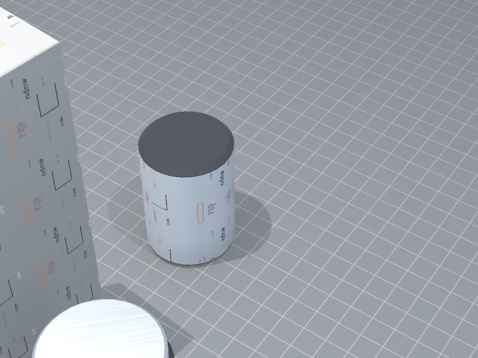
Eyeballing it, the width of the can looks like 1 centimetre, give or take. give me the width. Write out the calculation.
Distance ≈ 72.0 cm
Edges: (142, 189), (234, 186)
Apparent span = √((234 − 142)² + (189 − 186)²) = 92 px
Focal length ≈ 920 px
True span = distance × apparent span ÷ focal length = 72.0 × 92 ÷ 920 = 7.2 cm
